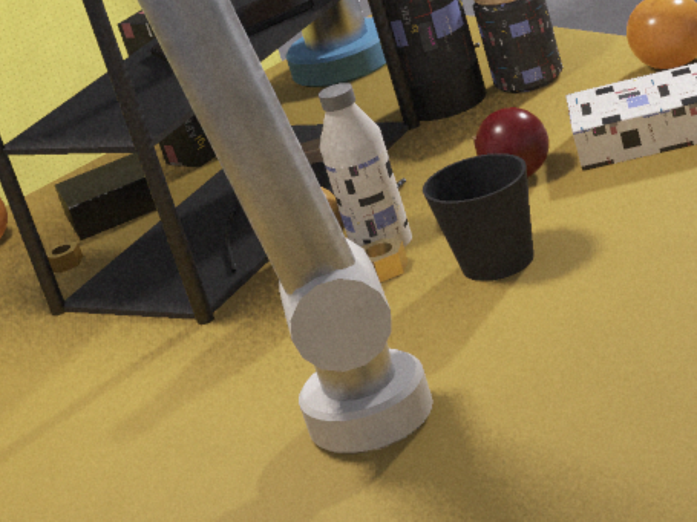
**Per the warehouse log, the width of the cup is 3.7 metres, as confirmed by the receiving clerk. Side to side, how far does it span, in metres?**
That 3.7 metres doesn't fit this picture. I'd estimate 0.07 metres.

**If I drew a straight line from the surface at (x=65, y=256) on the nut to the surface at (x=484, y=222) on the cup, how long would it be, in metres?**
around 0.49 metres

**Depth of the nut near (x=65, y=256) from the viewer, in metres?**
around 1.72 metres

